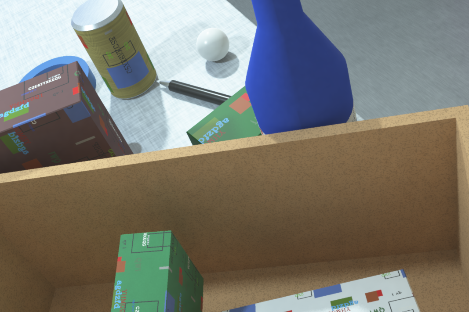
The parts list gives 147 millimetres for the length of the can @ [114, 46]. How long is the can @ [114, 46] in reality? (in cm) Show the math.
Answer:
Physical span ≈ 14.7 cm (given)
So the length is 14.7 cm.
